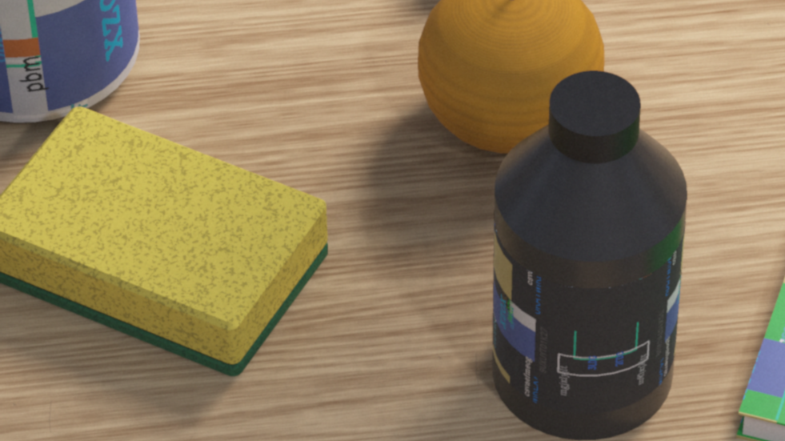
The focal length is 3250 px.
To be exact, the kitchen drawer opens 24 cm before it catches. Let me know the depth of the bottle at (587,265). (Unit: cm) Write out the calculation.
Physical size ≈ 6.4 cm
Opposite edges: (493, 252), (682, 258)
Size in pixels = √((682 - 493)² + (258 - 252)²) = 189 px
Distance = focal length · physical size / size in pixels = 3250 · 6.4 / 189 = 110.1 cm
